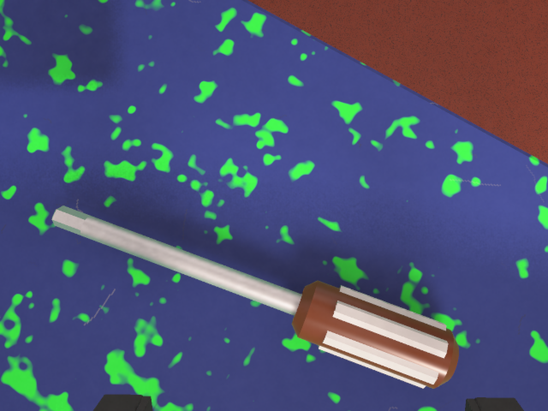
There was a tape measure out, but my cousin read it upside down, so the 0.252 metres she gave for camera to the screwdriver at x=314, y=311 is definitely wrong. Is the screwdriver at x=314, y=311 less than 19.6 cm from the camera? Yes.
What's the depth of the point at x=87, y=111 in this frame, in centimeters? Roughly 16.3 cm.
